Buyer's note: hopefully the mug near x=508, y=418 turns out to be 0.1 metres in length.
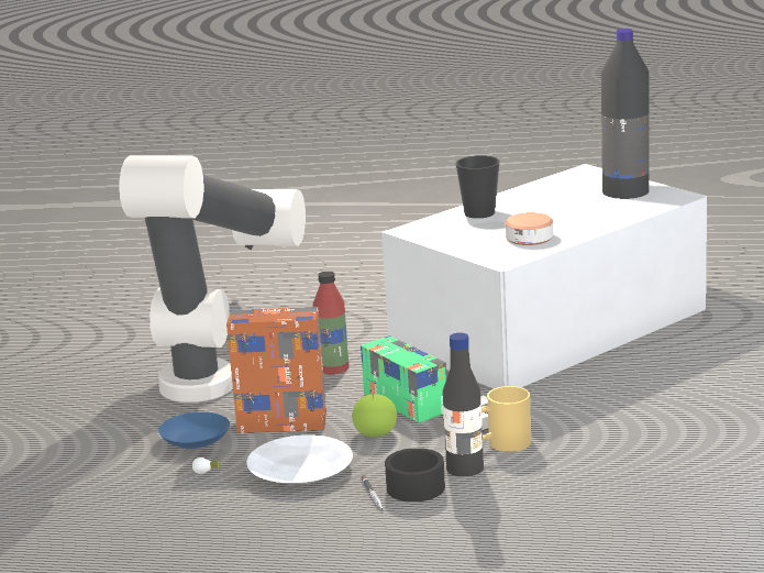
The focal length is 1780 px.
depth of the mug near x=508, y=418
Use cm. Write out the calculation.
Real size ≈ 11.1 cm
Edges: (506, 386), (506, 451)
Size in pixels = 451 - 386 = 65 px
Depth = focal length · real size / size in pixels = 1780 · 11.1 / 65 = 304.0 cm
